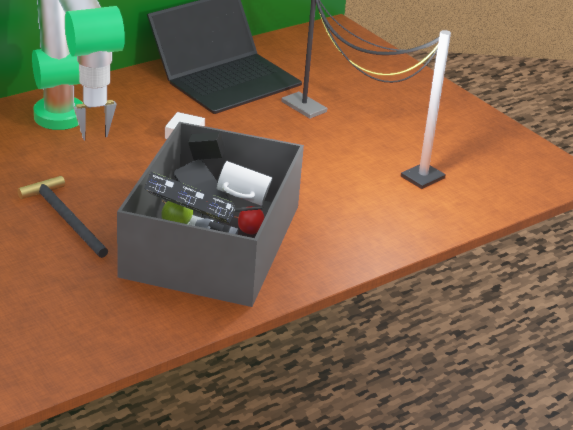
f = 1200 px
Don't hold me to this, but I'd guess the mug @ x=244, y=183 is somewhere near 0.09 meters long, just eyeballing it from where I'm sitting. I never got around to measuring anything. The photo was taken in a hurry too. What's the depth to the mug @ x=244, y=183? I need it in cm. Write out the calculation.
True span ≈ 10.6 cm
Edges: (221, 175), (266, 191)
Span in the image = √((266 - 221)² + (191 - 175)²) = 48 px
Depth = focal length × true span / span in the image = 1200 × 10.6 / 48 = 265.0 cm
